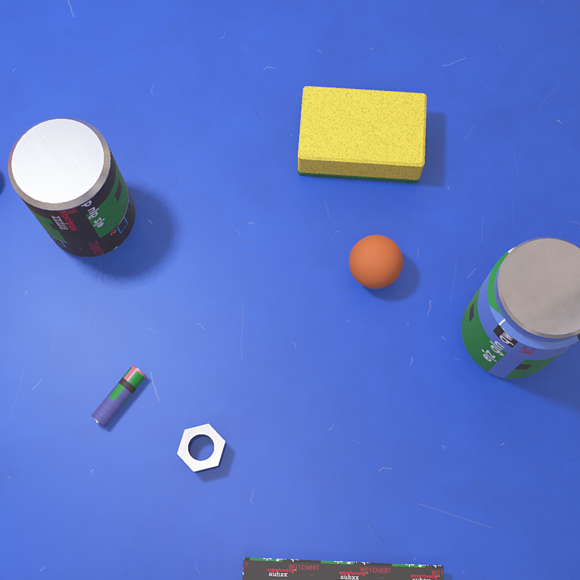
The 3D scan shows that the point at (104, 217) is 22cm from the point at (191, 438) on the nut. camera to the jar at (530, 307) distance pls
~71.1cm
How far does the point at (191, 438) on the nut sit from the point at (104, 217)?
22cm
